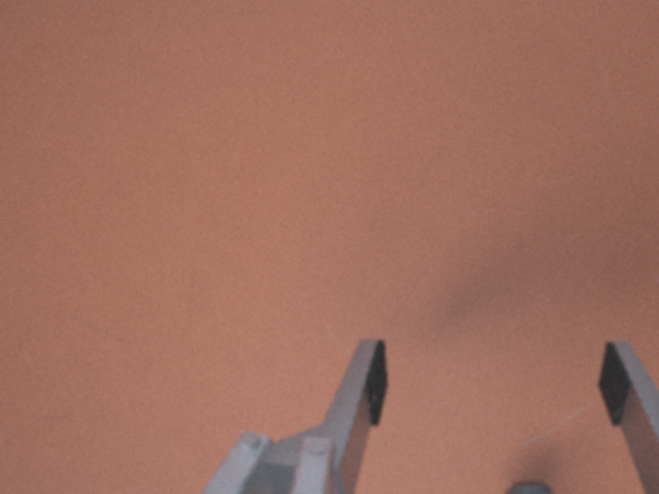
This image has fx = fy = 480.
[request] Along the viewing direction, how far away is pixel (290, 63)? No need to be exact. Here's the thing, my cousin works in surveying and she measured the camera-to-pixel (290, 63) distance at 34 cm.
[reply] I'll go with the given 34 cm.
